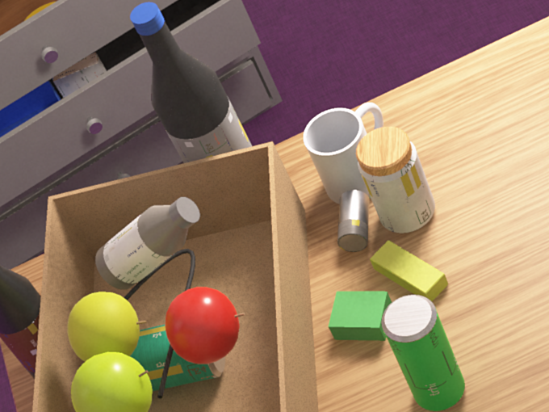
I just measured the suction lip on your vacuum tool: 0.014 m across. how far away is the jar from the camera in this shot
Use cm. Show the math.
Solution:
Actual span: about 12.1 cm
Edges: (375, 129), (415, 230)
Apparent span = sqrt((415 - 375)^2 + (230 - 129)^2) = 109 px
Focal length: about 1500 px
Depth = focal length * actual span / apparent span = 1500 * 12.1 / 109 = 166.5 cm
